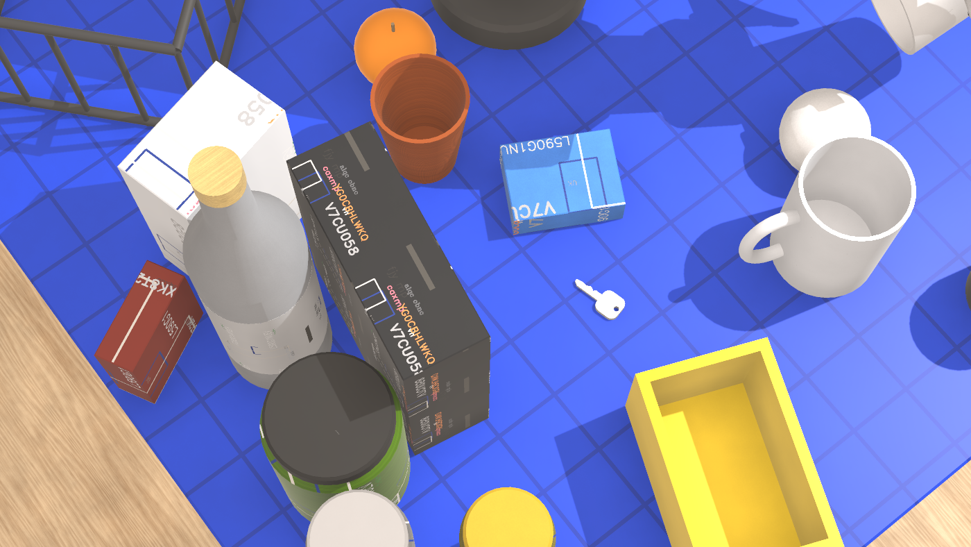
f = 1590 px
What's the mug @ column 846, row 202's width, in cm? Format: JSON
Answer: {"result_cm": 8}
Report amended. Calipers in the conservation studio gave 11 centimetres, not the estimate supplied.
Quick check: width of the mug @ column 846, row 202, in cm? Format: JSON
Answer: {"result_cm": 11}
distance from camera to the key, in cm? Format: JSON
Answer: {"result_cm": 158.4}
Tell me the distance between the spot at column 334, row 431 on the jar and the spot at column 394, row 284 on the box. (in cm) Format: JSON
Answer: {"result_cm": 13.4}
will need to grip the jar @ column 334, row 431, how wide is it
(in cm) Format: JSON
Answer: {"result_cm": 12}
